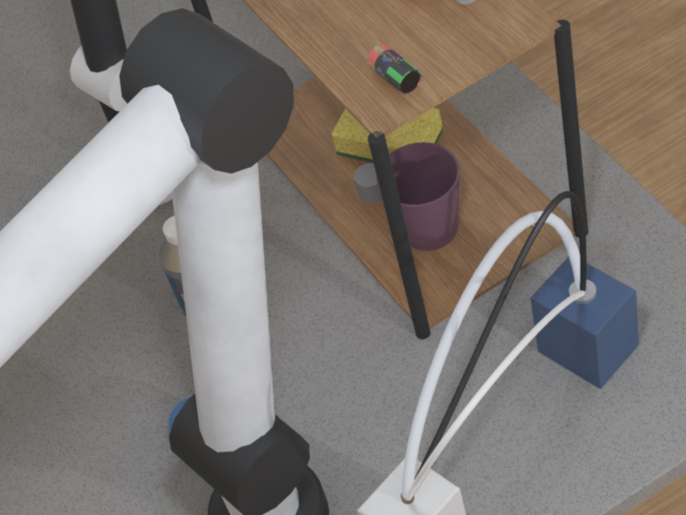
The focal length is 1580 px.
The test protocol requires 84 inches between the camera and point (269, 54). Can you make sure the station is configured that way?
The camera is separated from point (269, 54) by 79 inches.
